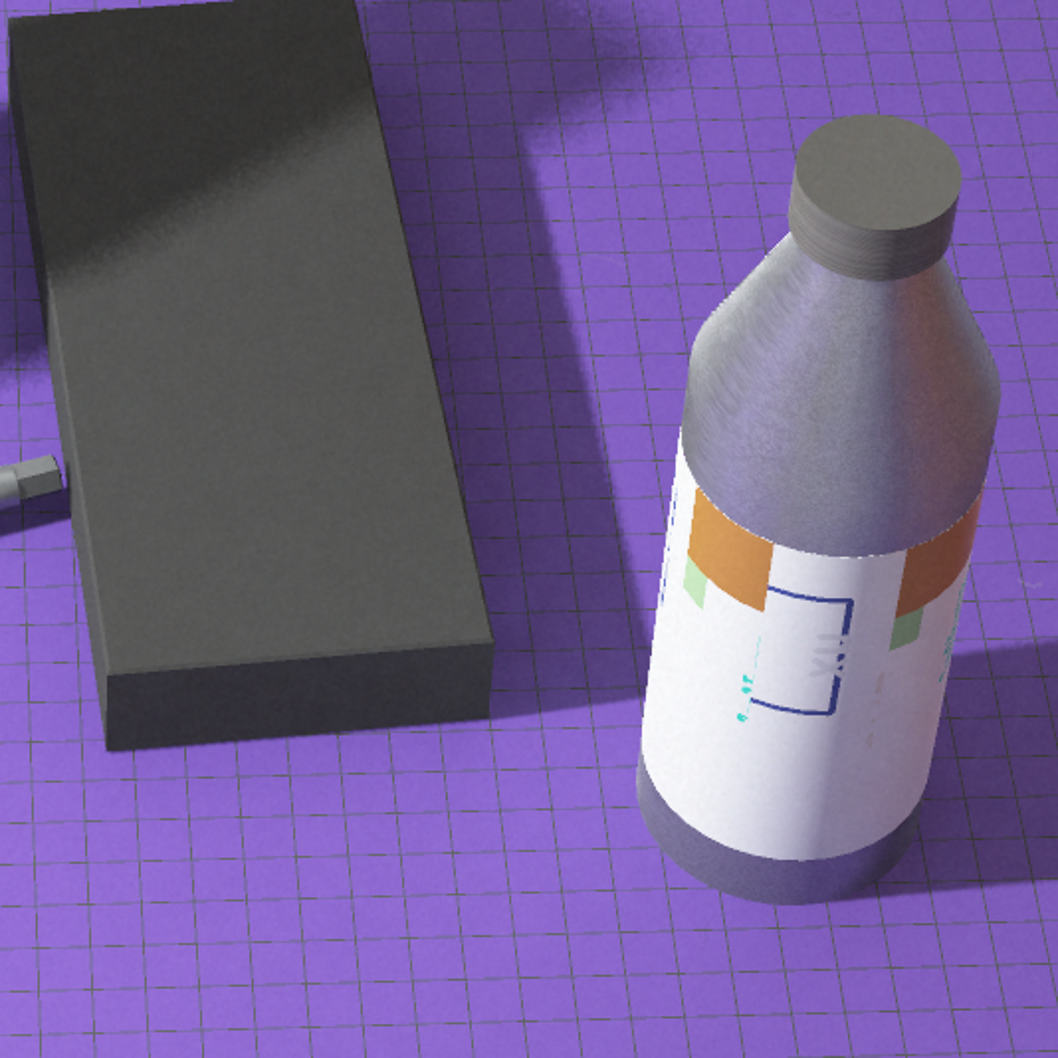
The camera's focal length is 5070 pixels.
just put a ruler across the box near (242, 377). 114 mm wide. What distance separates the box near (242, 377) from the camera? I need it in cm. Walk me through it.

Actual span: about 11.4 cm, as given
Edges: (53, 396), (428, 341)
Span in the image = sqrt((428 - 53)^2 + (396 - 341)^2) = 379 px
Distance from the camera = focal length * actual span / span in the image = 5070 * 11.4 / 379 = 152.5 cm
